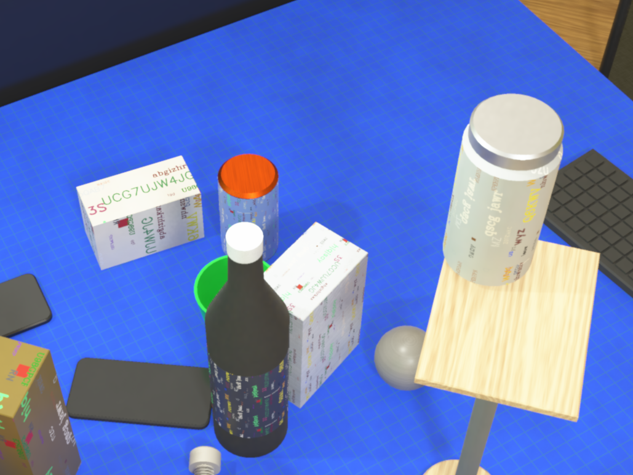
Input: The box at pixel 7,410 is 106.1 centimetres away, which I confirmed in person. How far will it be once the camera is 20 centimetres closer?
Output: That would be 86.1 centimetres.
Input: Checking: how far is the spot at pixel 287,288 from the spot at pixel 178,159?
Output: I get 33.7 centimetres.
